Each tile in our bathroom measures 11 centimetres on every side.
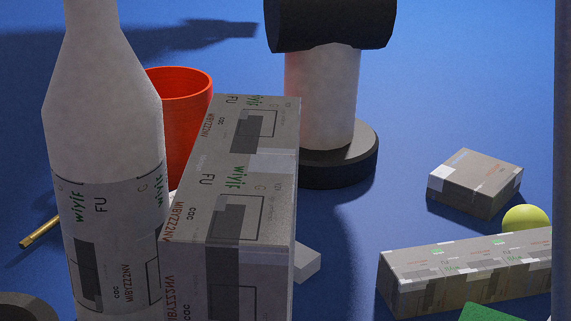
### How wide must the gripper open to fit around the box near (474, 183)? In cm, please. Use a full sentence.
The width of the box near (474, 183) is 8.6 centimetres.

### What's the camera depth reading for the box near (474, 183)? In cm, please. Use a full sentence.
Measured from the camera, the box near (474, 183) is 65.1 centimetres away.

